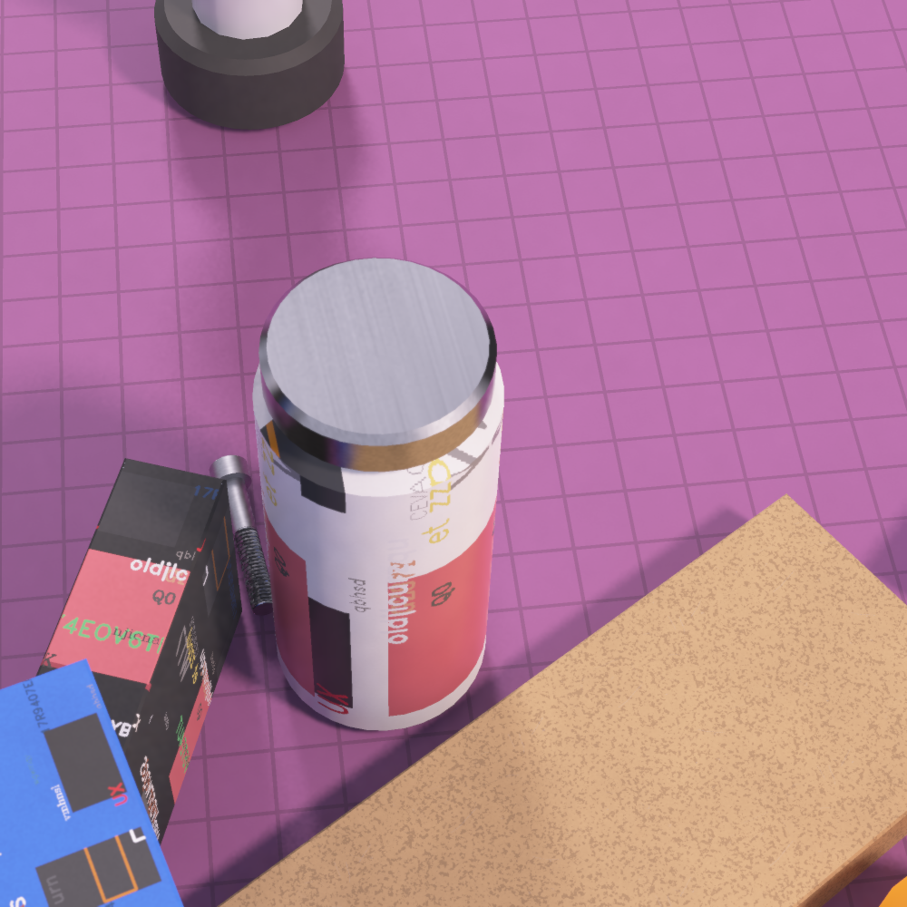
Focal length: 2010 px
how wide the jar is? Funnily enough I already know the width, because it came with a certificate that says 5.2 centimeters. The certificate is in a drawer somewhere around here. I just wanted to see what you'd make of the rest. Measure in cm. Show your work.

Actual span: about 5.2 cm (from the question)
No estimate is needed, so the answer is 5.2 cm.
